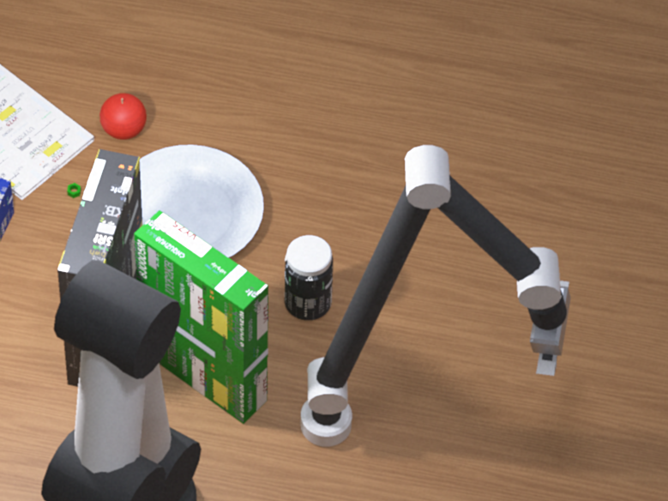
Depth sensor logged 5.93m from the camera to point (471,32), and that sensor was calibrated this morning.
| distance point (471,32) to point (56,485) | 1.55m |
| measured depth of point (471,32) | 5.93m |
